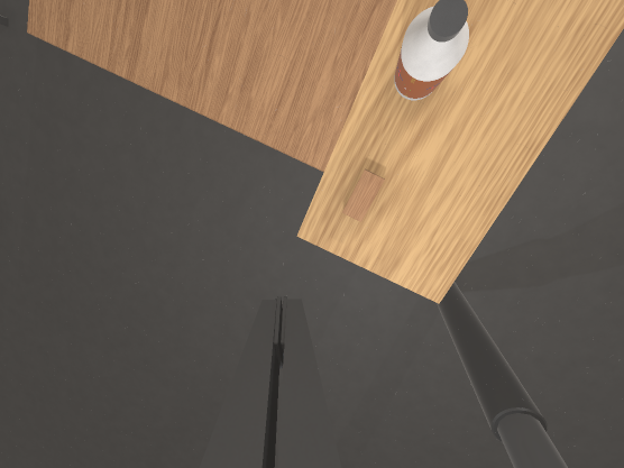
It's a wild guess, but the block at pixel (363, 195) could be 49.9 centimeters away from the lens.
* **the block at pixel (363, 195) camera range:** 50.1 centimeters
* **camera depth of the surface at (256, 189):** 126 centimeters
